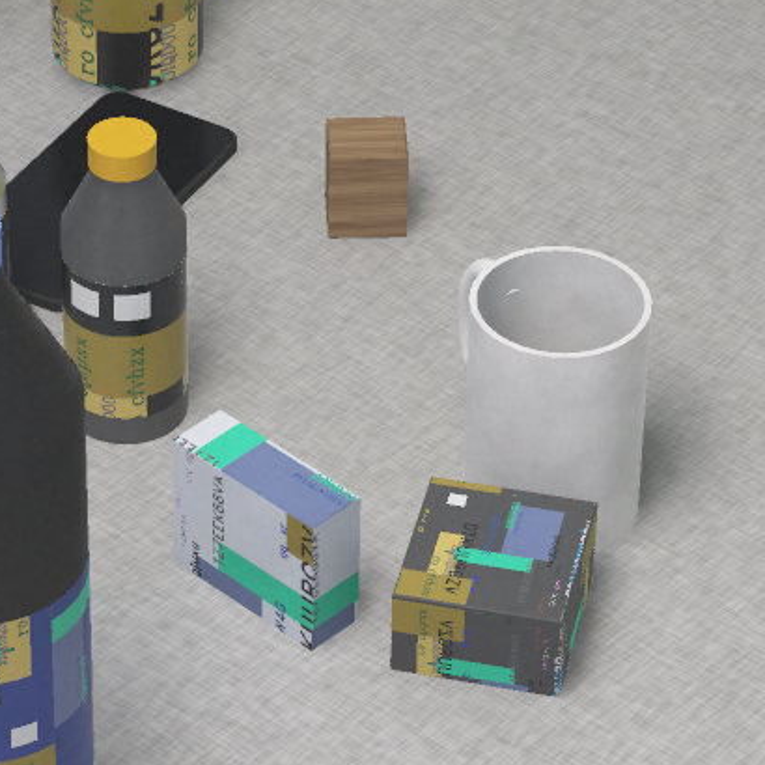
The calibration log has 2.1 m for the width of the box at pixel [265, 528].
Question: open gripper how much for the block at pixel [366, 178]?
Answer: 0.04 m

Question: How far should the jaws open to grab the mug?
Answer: 0.08 m

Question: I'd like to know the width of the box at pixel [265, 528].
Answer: It looks closer to 0.09 m, so I'd double-check that 2.1 m.

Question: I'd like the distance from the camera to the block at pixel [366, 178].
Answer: 2.21 m

